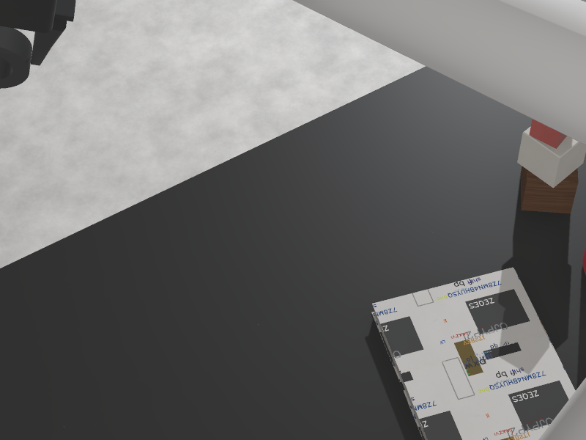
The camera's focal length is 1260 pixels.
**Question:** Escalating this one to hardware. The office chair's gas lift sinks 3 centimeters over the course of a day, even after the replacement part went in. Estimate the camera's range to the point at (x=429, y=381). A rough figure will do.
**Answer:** 100 centimeters

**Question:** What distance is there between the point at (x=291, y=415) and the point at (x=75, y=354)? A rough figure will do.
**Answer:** 19 centimeters

